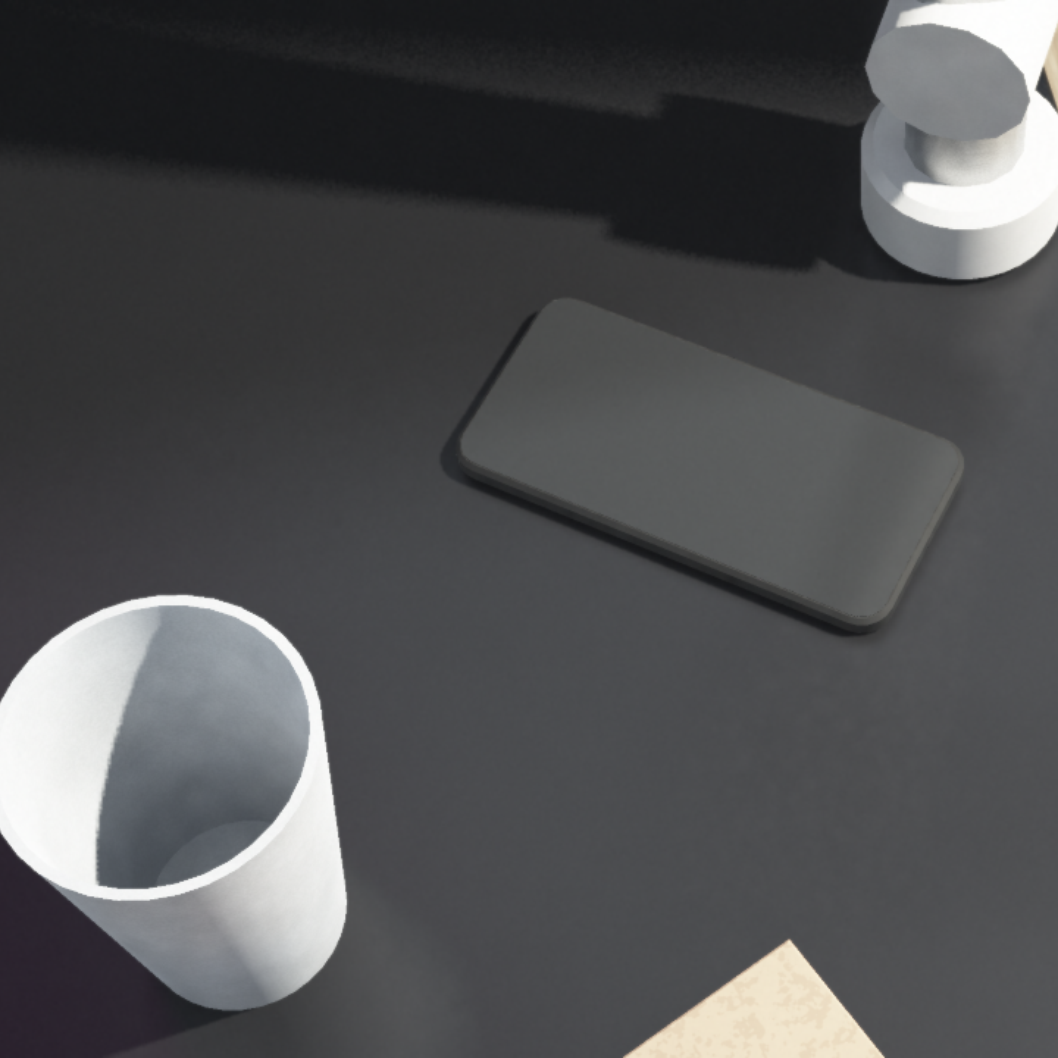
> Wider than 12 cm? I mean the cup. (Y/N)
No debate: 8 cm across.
N
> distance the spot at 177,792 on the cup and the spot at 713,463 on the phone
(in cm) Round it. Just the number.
19
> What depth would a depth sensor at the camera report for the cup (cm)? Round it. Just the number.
72
